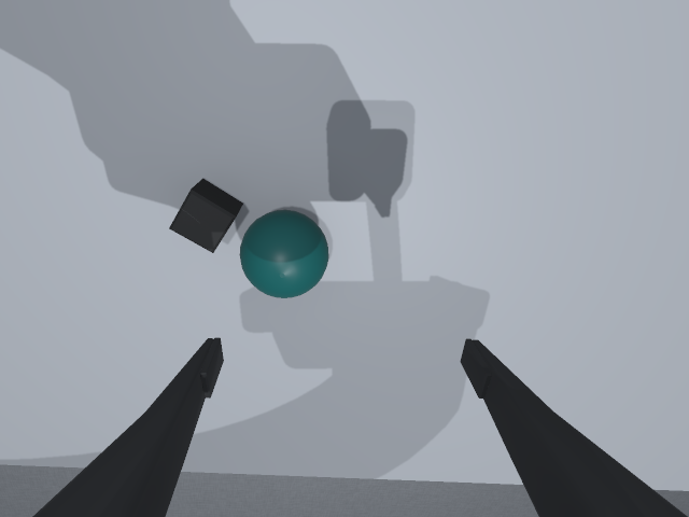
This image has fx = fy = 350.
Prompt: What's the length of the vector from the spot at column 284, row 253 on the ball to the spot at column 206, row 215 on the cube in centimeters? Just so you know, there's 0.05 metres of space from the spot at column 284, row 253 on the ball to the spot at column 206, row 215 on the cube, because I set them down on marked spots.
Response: You said it's 5 centimeters.

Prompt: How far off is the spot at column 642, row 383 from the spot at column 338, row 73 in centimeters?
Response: 36.4 centimeters

